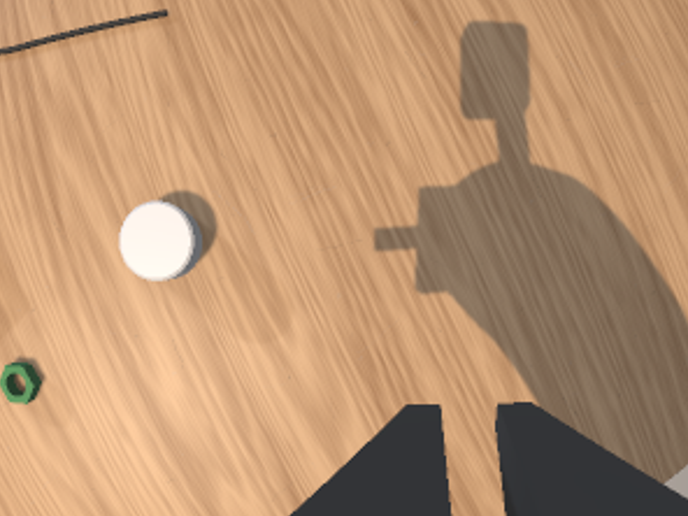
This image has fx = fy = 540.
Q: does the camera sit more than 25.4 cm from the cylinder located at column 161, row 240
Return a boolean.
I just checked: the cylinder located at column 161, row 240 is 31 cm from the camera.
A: True.
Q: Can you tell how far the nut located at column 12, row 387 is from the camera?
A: The camera is 32.6 cm from the nut located at column 12, row 387.
